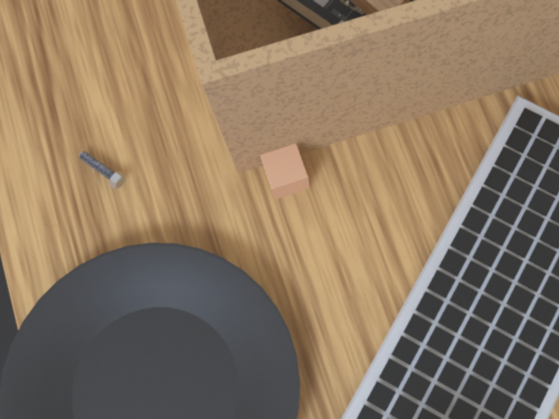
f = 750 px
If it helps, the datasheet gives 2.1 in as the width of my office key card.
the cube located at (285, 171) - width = 1.2 in
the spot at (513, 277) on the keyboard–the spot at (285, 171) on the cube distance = 7.5 in
